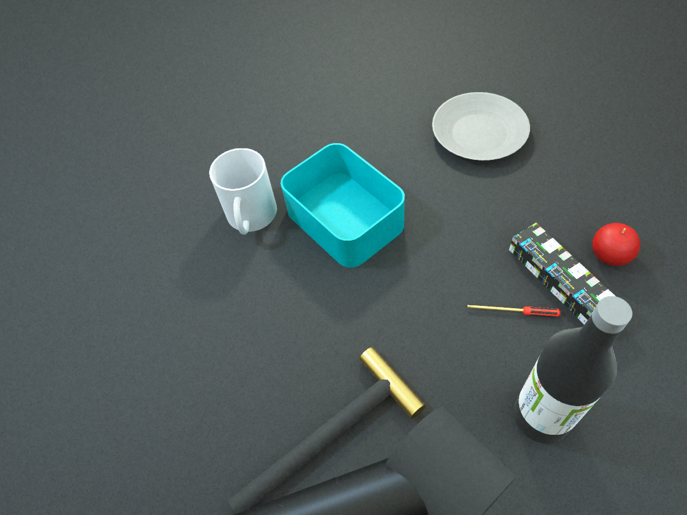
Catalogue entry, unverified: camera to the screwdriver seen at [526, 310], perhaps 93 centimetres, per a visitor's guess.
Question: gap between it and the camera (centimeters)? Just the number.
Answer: 83.9

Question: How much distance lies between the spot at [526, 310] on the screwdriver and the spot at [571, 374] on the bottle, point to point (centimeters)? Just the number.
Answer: 26.2

